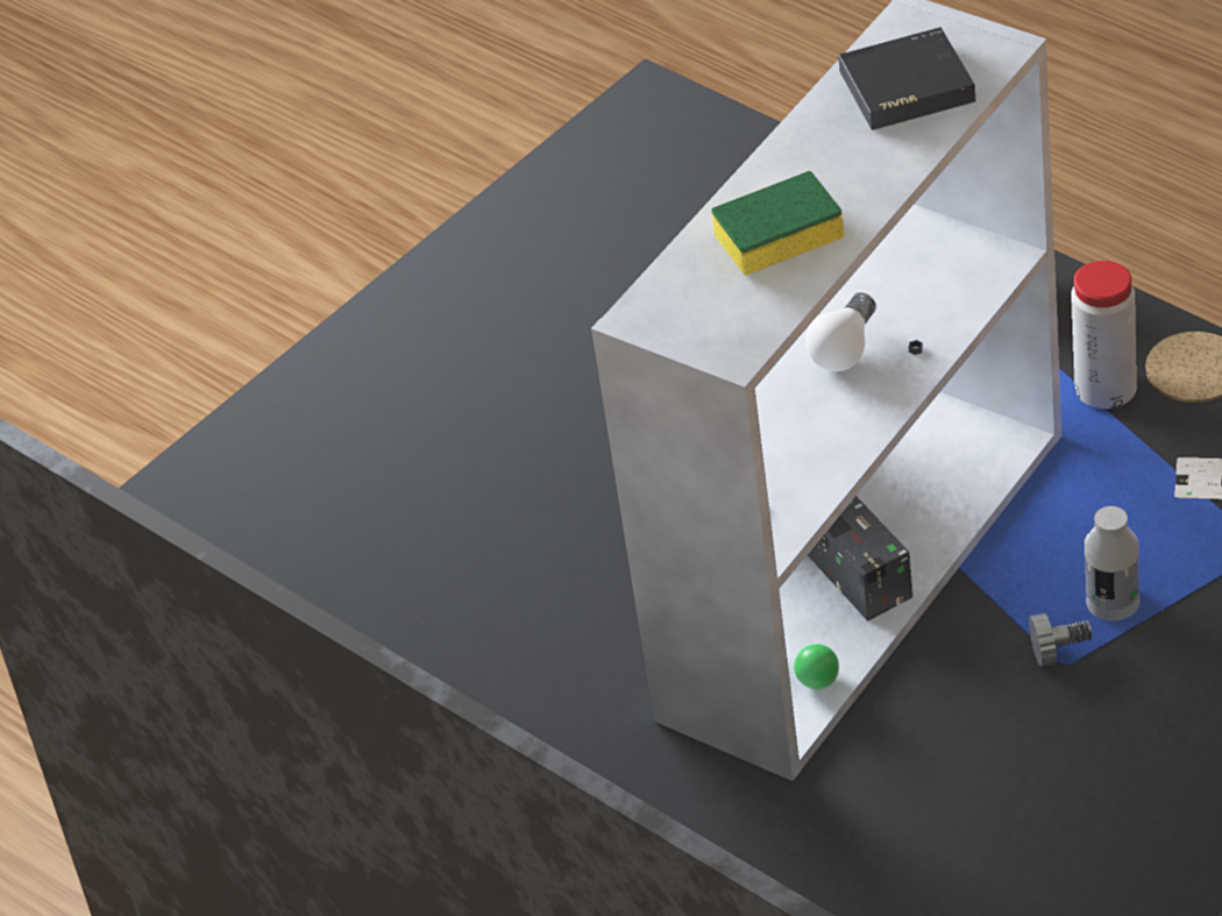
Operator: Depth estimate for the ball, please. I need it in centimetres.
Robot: 346 centimeters
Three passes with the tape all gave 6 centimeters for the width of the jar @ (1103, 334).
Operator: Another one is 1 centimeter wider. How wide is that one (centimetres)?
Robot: 7 centimeters
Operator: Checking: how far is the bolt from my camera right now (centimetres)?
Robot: 348 centimeters
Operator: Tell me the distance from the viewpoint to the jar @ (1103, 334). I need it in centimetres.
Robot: 365 centimeters
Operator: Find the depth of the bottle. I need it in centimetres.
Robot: 348 centimeters
